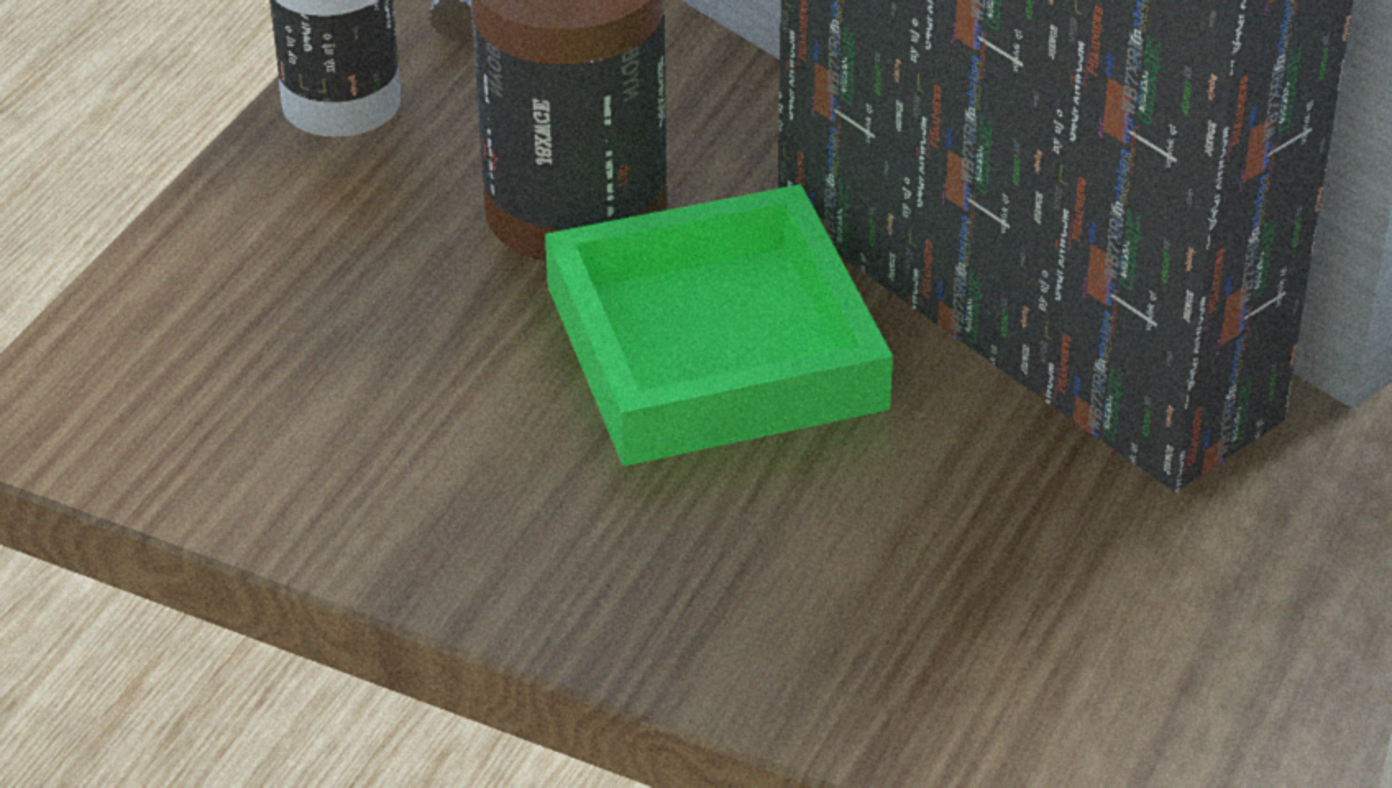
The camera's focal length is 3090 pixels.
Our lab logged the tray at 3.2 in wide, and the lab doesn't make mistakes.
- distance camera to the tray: 35.3 in.
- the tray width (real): 3.2 in.
